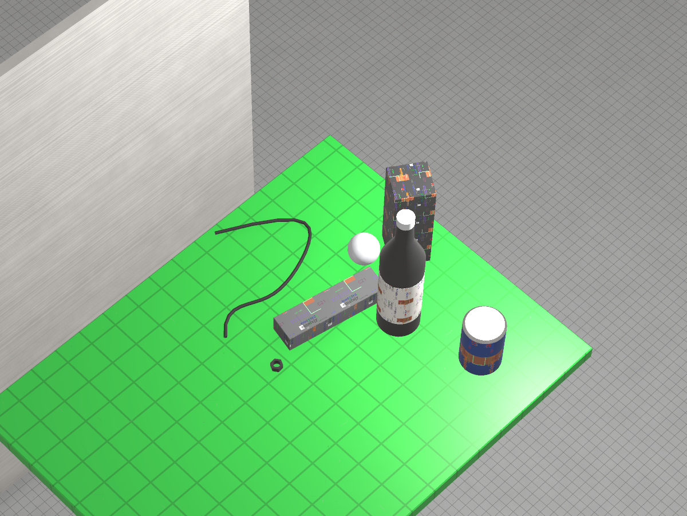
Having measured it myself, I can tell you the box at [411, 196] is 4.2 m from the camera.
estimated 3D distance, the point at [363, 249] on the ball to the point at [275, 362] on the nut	0.3 m
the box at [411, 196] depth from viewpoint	4.2 m
